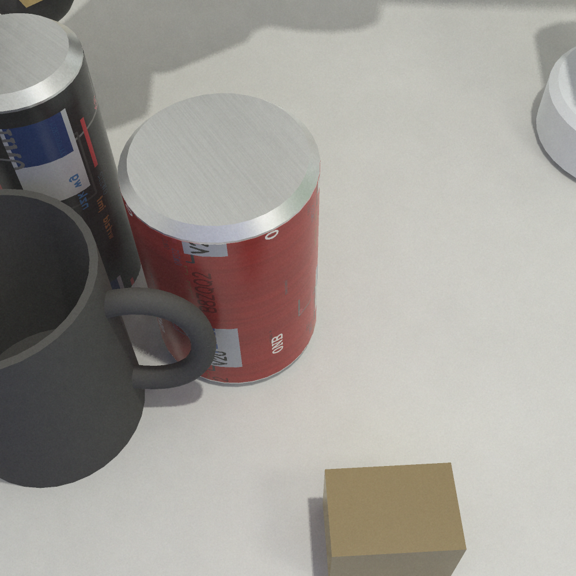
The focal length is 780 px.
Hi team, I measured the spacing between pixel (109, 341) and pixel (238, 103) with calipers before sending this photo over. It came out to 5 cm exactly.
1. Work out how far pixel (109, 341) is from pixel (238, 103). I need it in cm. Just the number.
5
